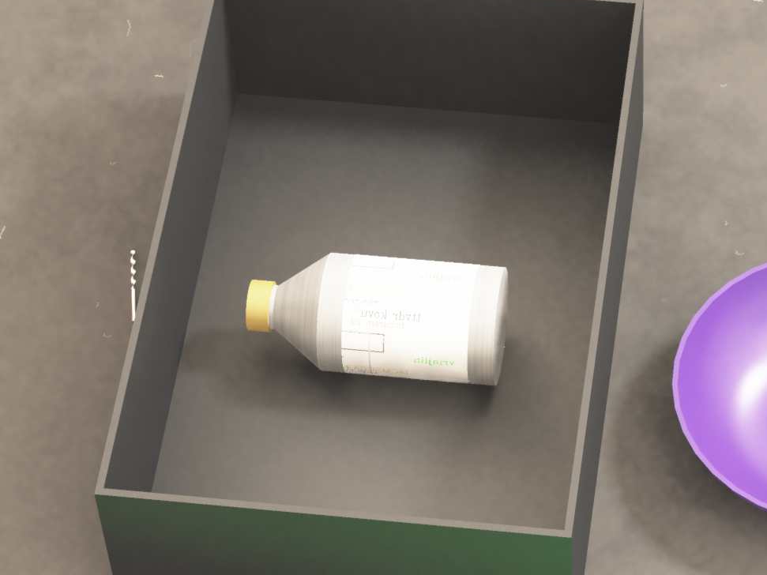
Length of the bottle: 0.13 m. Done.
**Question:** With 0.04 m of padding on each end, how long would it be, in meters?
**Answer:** 0.21 m

